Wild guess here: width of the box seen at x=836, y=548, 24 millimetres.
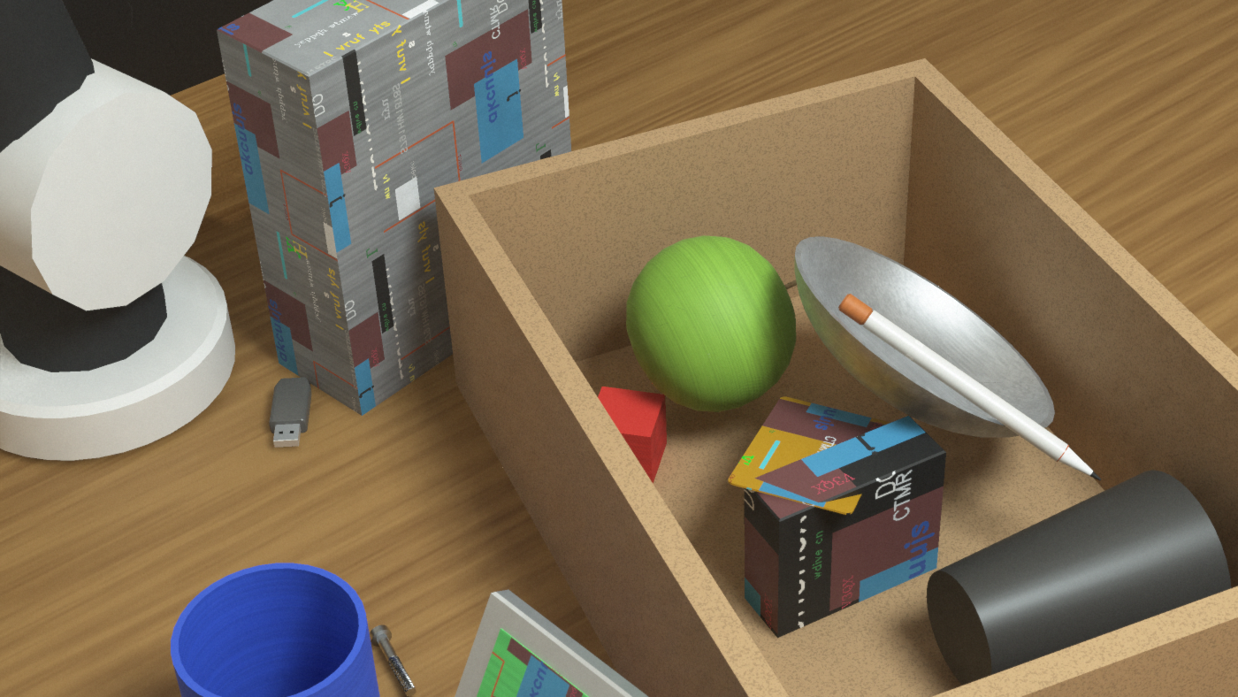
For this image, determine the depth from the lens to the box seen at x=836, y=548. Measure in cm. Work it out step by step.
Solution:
Actual span: about 9.3 cm
Edges: (744, 567), (944, 479)
Span in pixels = sqrt((944 - 744)^2 + (567 - 479)^2) = 219 px
Focal length: about 2050 px
Distance = focal length * actual span / span in pixels = 2050 * 9.3 / 219 = 87.1 cm
